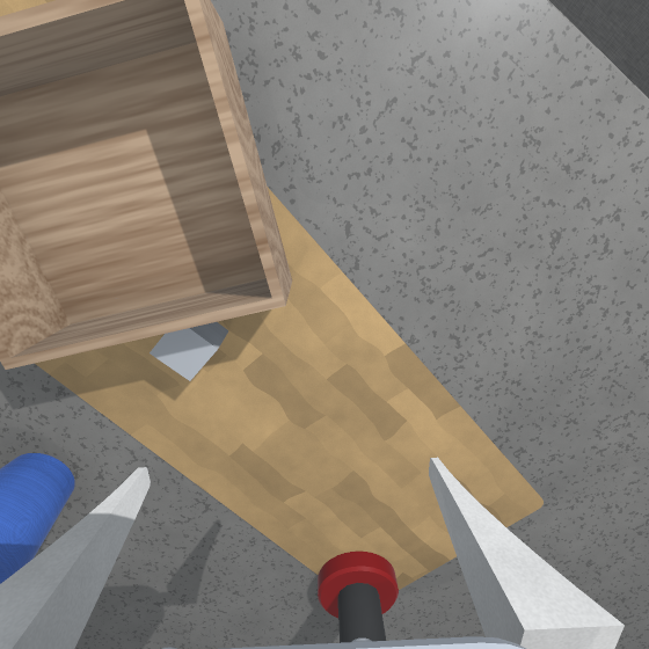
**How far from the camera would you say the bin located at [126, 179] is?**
About 25.6 cm.

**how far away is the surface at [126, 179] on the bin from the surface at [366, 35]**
About 19 cm.

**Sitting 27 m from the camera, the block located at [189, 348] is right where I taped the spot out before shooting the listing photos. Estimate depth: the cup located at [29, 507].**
About 30 cm.

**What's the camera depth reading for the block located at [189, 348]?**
Roughly 26.8 cm. The 27 m figure must have the wrong number or unit.

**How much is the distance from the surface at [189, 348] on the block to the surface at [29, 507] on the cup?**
About 20 cm.

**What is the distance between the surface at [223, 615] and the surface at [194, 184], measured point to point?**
About 49 cm.

